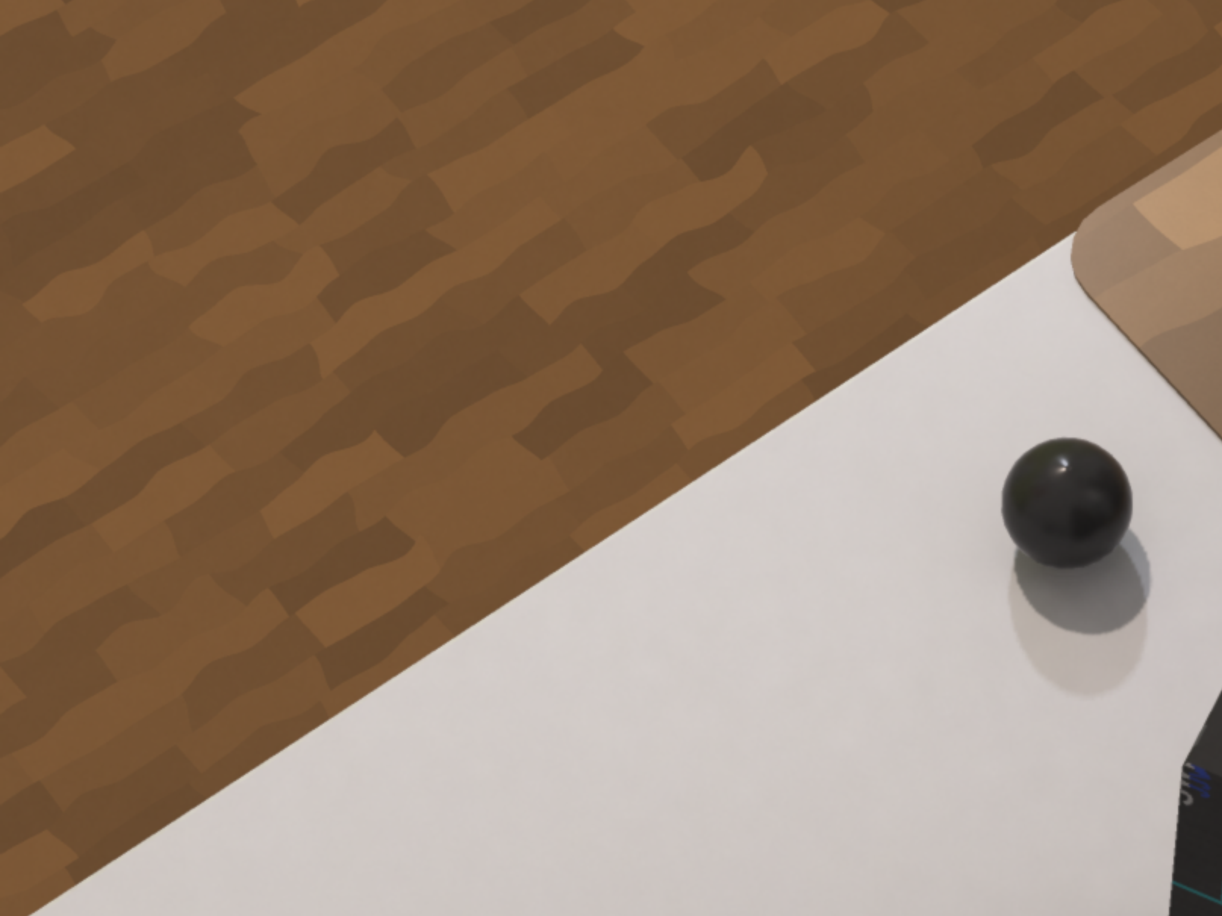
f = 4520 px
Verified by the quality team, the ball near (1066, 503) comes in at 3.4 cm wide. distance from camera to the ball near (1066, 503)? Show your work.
Real size = 3.4 cm (your figure)
Endpoints: (1001, 503), (1131, 503)
Apparent size = 1131 - 1001 = 130 px
Distance from the camera = focal length * real size / apparent size = 4520 * 3.4 / 130 = 118.2 cm
